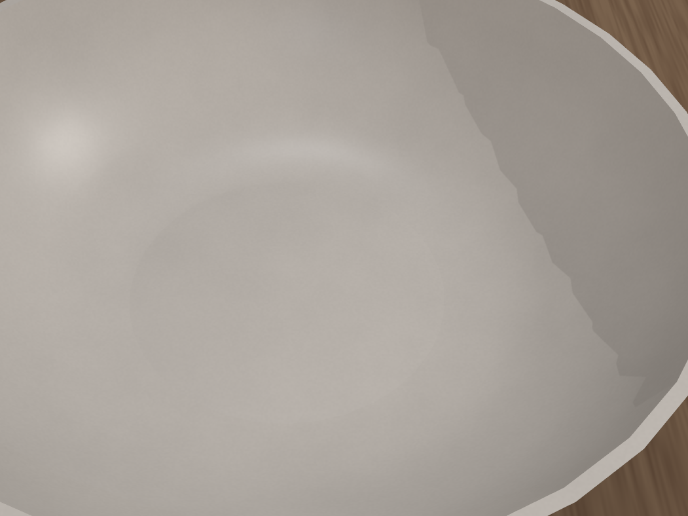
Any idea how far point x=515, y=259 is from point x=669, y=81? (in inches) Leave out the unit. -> 4.3
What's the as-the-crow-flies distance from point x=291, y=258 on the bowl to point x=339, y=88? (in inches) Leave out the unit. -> 2.3
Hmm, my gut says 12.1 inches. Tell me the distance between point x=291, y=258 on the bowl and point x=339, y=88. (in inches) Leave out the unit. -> 2.3
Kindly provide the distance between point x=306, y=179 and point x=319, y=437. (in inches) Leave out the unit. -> 3.3
